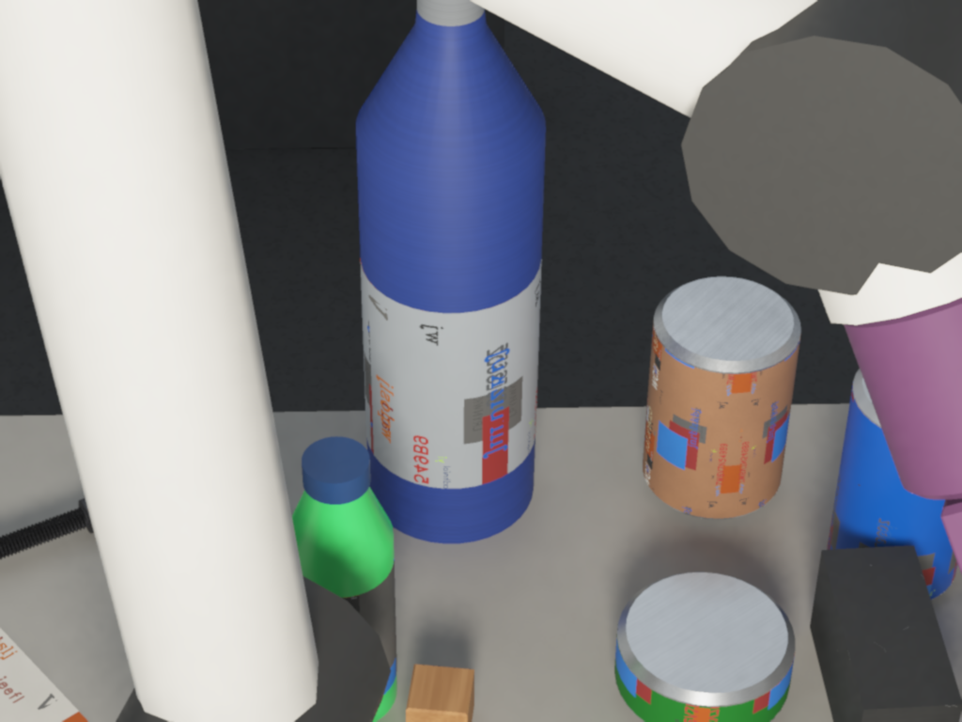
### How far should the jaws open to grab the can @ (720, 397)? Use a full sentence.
The true width of the can @ (720, 397) is 7.3 cm.

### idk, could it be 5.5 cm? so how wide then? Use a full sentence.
The can @ (720, 397) measures 7.3 cm across.

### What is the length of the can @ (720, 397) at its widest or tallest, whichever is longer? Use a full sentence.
The span of the can @ (720, 397) along its longest direction is 12.6 cm.

